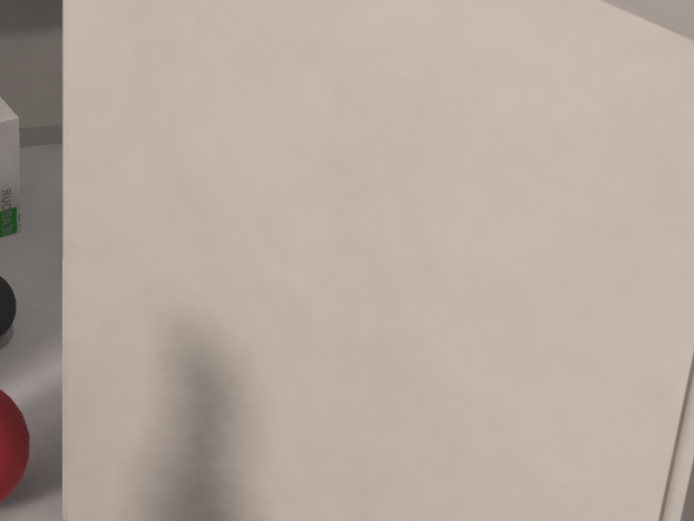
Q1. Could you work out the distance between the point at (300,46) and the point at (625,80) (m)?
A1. around 0.15 m

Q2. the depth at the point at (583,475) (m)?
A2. around 0.88 m

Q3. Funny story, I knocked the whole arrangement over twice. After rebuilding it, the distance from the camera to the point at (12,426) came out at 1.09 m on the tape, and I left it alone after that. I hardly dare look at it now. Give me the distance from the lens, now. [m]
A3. 1.09 m

